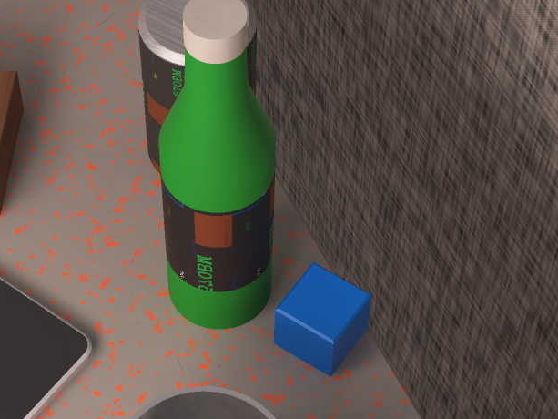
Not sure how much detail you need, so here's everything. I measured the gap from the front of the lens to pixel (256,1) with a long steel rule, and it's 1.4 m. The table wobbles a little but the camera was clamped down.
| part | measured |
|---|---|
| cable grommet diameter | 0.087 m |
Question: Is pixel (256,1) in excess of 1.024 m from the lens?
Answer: Yes

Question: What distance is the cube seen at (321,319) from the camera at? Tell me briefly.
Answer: That's 0.699 m.

